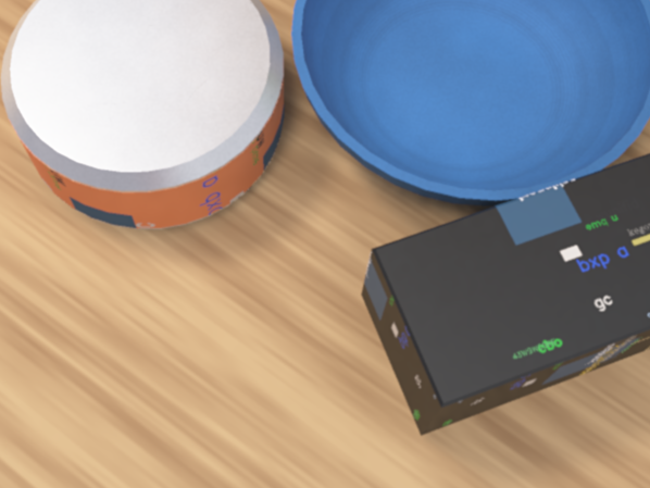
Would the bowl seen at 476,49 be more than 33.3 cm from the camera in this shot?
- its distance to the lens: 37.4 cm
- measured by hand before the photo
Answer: yes
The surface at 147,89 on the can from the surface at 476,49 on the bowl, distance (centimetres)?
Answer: 14.3 cm
